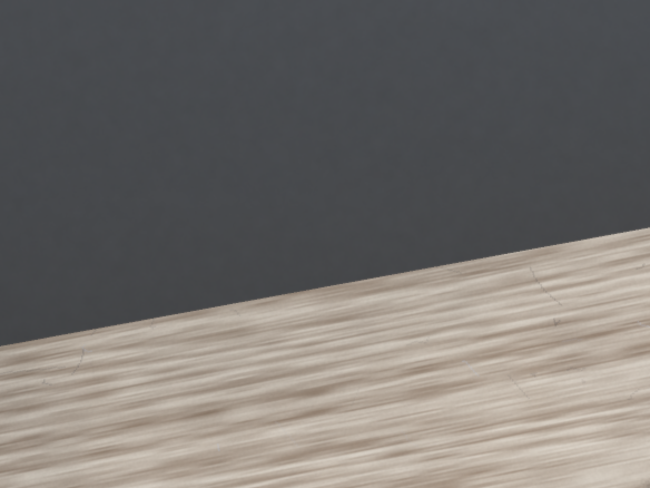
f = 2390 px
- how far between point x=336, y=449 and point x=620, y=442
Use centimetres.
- approximately 7.9 centimetres
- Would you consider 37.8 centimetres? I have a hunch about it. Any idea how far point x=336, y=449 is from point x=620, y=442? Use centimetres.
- approximately 7.9 centimetres
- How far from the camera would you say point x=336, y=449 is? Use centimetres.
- approximately 66.9 centimetres
